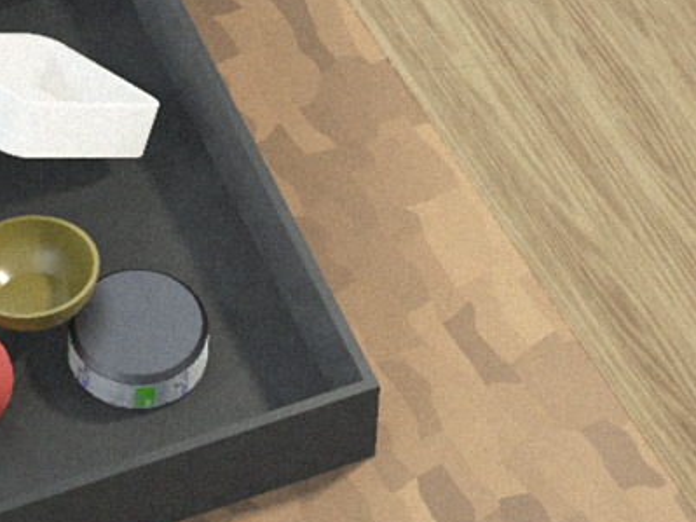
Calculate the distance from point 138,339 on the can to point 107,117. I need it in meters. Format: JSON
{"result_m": 0.14}
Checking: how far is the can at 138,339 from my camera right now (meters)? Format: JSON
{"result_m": 5.49}
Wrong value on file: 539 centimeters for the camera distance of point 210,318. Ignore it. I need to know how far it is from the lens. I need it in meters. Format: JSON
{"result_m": 5.55}
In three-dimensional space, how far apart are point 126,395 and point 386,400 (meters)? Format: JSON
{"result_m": 0.16}
